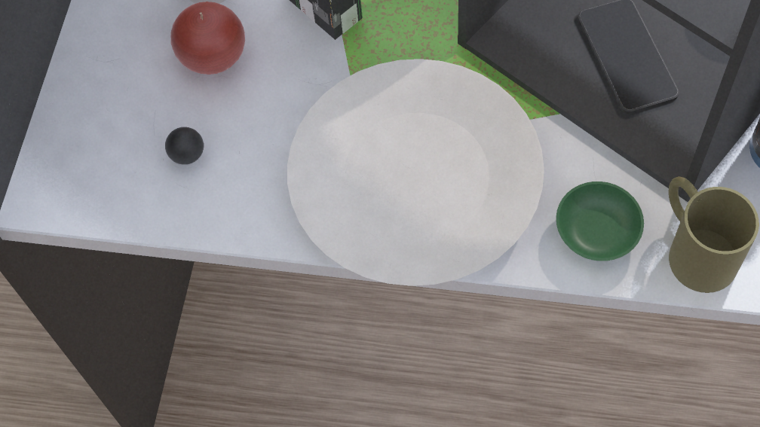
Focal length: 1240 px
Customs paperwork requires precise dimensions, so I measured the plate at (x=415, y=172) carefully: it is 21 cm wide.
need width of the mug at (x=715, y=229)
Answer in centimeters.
The mug at (x=715, y=229) measures 6 cm across.
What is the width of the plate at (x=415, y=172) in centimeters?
Measured across, the plate at (x=415, y=172) comes to 21 cm.
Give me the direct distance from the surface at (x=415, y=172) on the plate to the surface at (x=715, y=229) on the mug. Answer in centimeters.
The Euclidean distance from the surface at (x=415, y=172) on the plate to the surface at (x=715, y=229) on the mug measures 25 cm.
